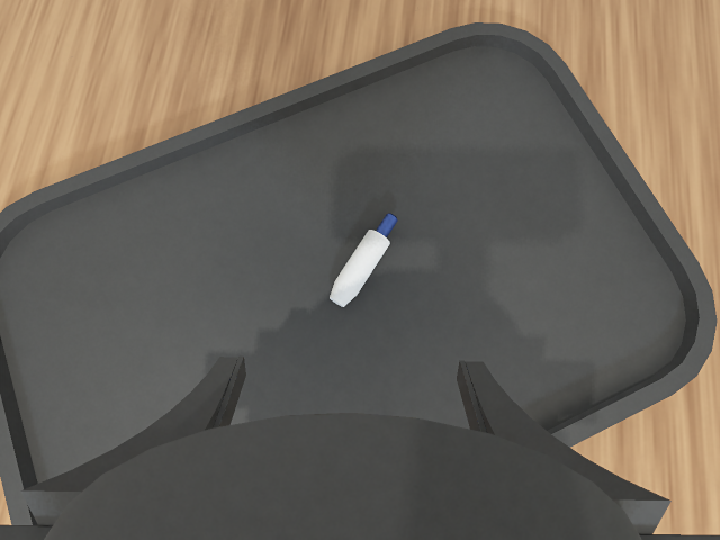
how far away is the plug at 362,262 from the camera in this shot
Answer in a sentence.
Along the camera's viewing axis, the plug at 362,262 is 178 mm out.
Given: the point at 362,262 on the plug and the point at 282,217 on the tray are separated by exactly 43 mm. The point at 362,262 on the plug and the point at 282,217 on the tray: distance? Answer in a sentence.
The direct distance between the point at 362,262 on the plug and the point at 282,217 on the tray works out to 43 mm.
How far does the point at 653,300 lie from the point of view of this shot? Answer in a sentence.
The camera is separated from the point at 653,300 by 186 mm.
